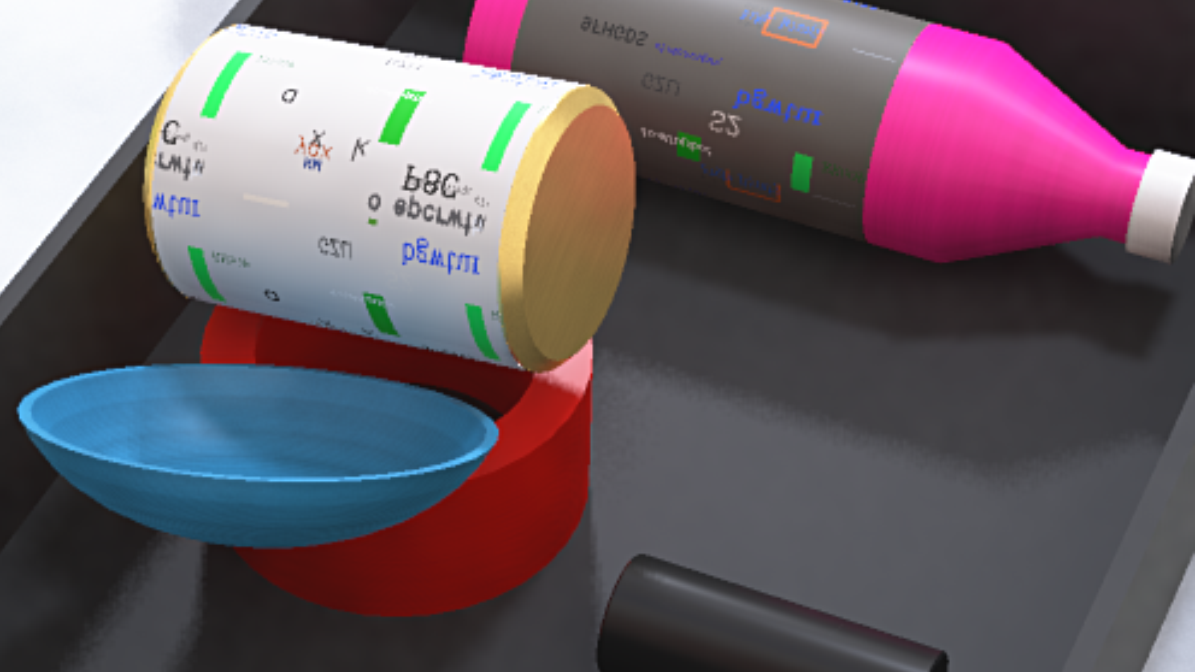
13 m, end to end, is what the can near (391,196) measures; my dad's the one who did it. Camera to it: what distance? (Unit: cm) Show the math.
13 m can't be right, so I'll go by the picture.
Physical size ≈ 12.7 cm
Edge pixels: (149, 140), (627, 243)
Apparent size = sqrt((627 - 149)^2 + (243 - 140)^2) = 489 px
Focal length ≈ 3570 px
Depth = focal length * physical size / apparent size = 3570 * 12.7 / 489 = 92.7 cm
